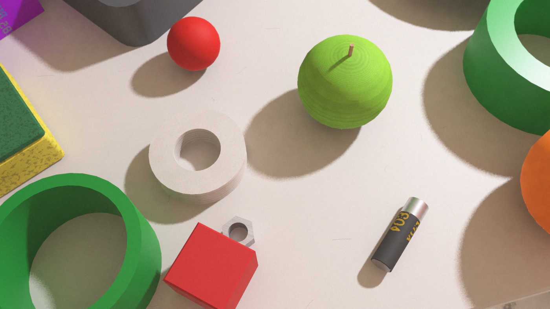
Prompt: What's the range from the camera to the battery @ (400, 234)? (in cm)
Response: Roughly 29.2 cm

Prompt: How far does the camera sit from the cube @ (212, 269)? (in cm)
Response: Roughly 26.1 cm

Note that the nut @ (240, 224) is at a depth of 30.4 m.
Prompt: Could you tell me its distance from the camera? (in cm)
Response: It looks closer to 30.4 cm, so I'd double-check that 30.4 m.

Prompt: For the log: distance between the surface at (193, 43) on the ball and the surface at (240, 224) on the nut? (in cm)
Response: Roughly 13.3 cm

